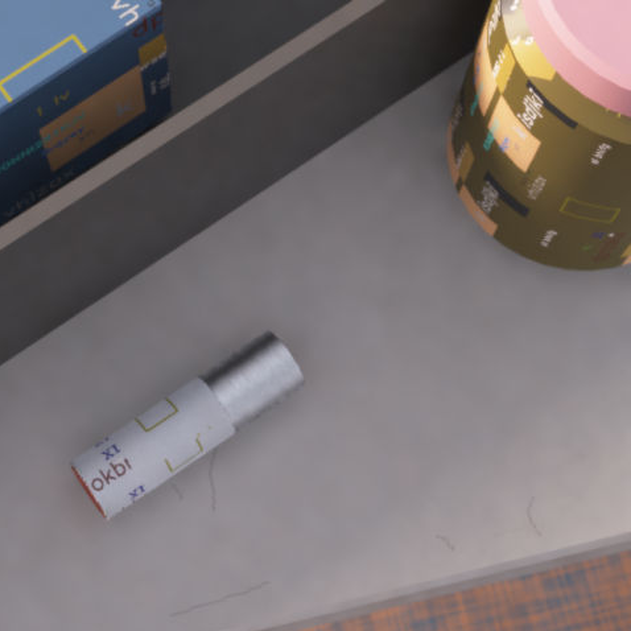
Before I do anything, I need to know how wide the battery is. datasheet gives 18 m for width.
I think there's been a mix-up: it looks like 18 millimeters, not 18 m.
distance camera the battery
Depth: 401 millimeters.
